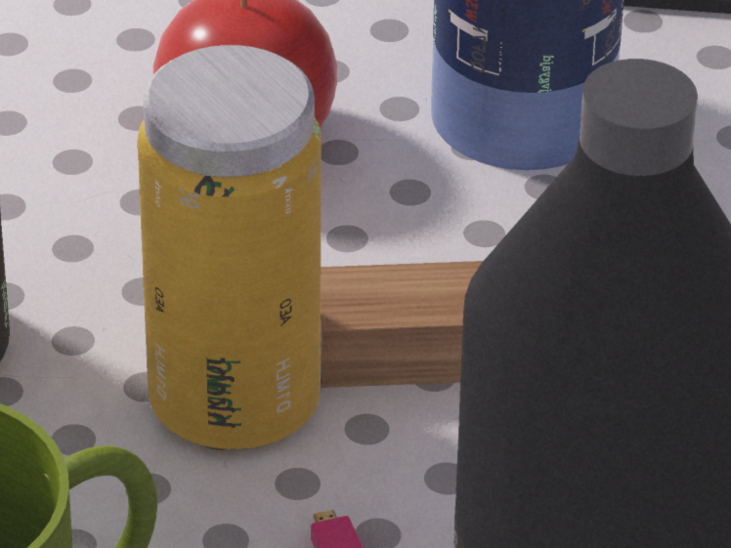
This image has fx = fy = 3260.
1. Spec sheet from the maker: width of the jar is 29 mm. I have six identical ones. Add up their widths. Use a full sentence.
That comes to 174 mm.
